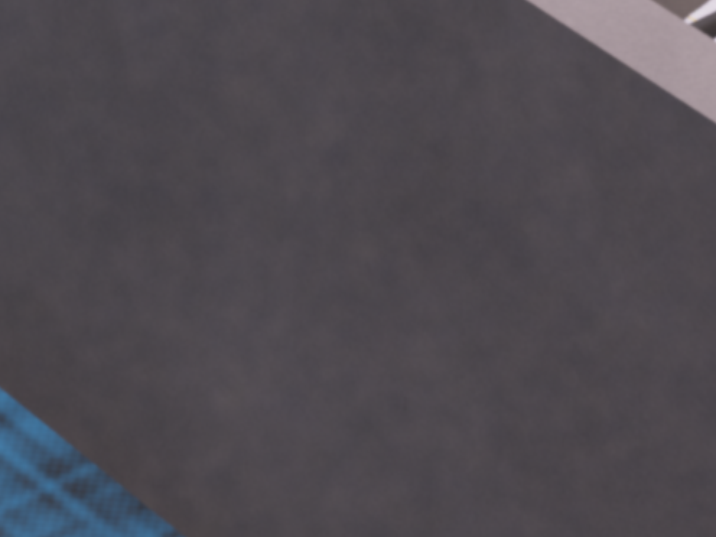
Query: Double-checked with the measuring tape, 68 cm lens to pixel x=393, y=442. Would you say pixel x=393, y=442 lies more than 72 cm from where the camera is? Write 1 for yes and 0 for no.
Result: 0
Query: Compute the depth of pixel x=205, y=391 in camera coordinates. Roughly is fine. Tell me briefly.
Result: It's 71 cm away.
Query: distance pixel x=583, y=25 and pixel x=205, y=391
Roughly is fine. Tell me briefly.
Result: It comes to 12 cm.
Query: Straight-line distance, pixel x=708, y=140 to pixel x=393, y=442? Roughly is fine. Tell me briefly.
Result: 9 cm
